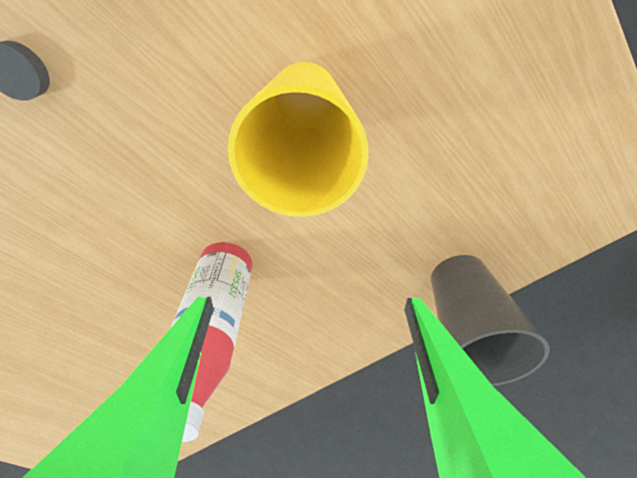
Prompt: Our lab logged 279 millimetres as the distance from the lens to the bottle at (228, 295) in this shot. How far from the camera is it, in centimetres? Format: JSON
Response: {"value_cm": 27.9}

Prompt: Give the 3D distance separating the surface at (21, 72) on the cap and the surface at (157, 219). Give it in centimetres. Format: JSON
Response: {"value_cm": 13.3}

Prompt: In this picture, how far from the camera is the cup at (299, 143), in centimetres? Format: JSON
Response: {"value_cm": 23.7}

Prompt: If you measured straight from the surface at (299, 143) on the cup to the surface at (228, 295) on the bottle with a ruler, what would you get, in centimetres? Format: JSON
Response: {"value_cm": 13.2}

